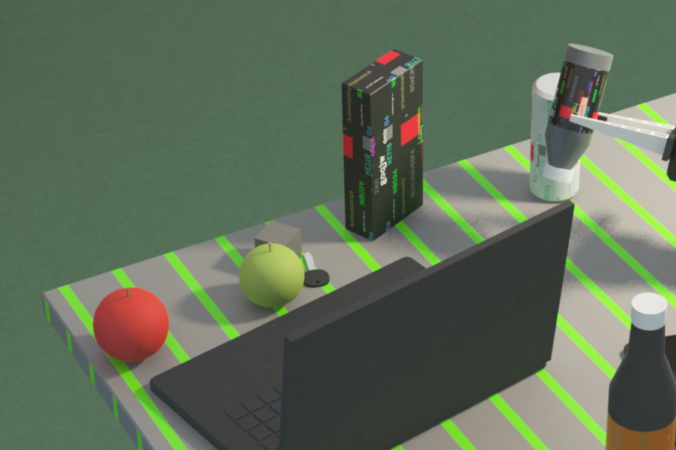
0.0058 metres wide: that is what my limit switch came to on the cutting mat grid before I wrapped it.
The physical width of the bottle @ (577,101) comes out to 0.04 metres.
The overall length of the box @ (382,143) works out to 0.19 metres.
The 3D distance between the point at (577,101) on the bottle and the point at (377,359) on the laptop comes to 0.41 metres.
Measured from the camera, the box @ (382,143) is 2.37 metres away.
